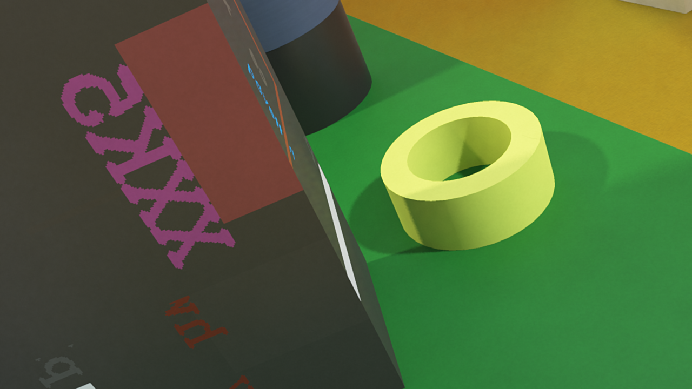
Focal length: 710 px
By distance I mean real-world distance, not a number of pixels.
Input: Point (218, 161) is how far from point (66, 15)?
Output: 3.6 cm
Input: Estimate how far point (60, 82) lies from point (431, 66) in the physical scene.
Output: 20.6 cm
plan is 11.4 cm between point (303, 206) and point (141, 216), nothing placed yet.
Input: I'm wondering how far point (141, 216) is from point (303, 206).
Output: 3.1 cm
